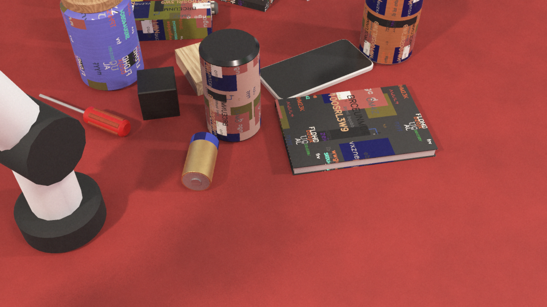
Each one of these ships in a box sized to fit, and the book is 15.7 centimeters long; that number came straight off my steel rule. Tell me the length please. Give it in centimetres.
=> 15.7
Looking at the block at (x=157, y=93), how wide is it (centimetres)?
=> 4.2
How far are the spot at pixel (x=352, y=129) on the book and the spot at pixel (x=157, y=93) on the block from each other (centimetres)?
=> 21.5
